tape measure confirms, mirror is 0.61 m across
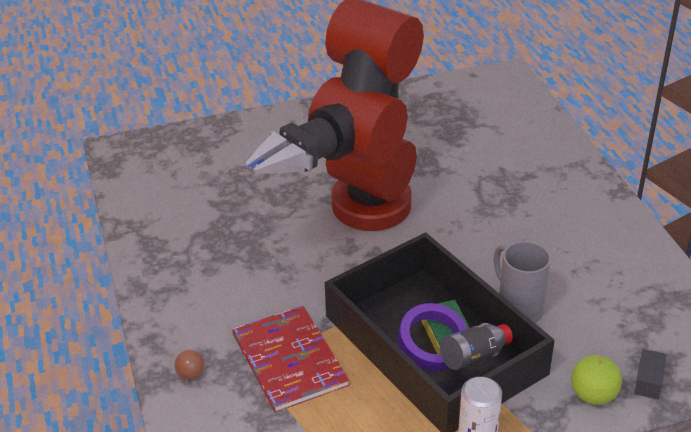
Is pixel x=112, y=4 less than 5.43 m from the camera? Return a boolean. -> True
